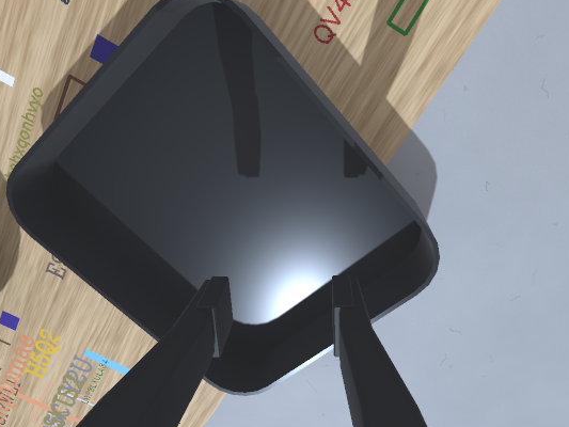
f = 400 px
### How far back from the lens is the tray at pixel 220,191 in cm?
approximately 18 centimetres

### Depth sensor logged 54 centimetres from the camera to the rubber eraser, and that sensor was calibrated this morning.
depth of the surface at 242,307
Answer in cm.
approximately 20 centimetres

